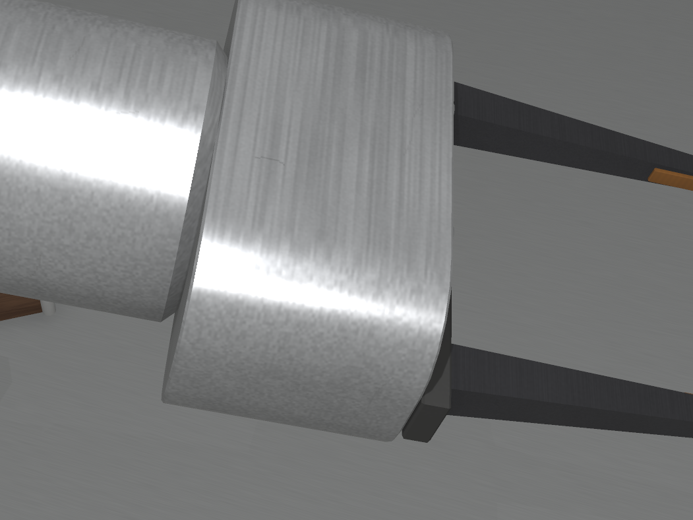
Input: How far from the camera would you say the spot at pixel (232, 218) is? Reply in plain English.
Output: The camera is 22.4 centimetres from the spot at pixel (232, 218).
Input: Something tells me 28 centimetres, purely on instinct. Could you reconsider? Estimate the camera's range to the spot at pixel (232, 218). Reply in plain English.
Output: Around 22.4 centimetres.
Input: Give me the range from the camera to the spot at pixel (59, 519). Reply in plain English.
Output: Roughly 140.8 centimetres from the viewpoint.
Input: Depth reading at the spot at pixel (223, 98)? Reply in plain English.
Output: It's roughly 24.1 centimetres from the lens.
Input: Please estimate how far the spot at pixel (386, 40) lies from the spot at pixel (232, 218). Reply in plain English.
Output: roughly 6.2 centimetres
